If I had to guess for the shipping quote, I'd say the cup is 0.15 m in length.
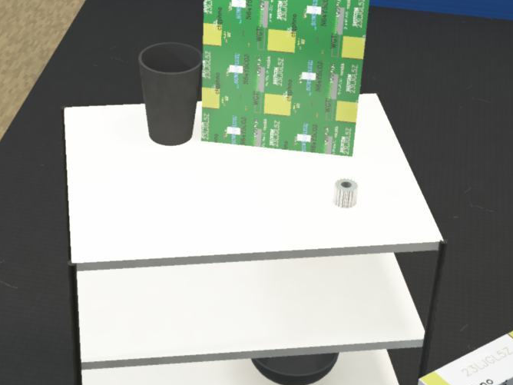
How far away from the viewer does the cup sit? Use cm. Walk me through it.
Actual size ≈ 12.3 cm
Edges: (170, 42), (170, 145)
Size in the image = 145 - 42 = 103 px
Focal length ≈ 1230 px
Depth = focal length × actual size / size in the image = 1230 × 12.3 / 103 = 146.9 cm
